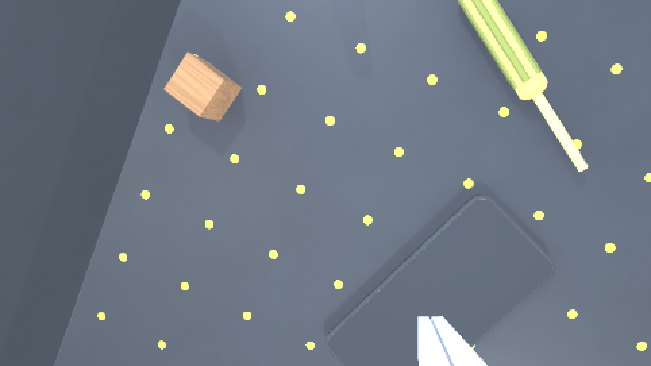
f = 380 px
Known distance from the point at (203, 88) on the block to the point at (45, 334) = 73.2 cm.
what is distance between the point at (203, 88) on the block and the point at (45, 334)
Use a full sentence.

The 3D distance between the point at (203, 88) on the block and the point at (45, 334) comes to 73.2 cm.

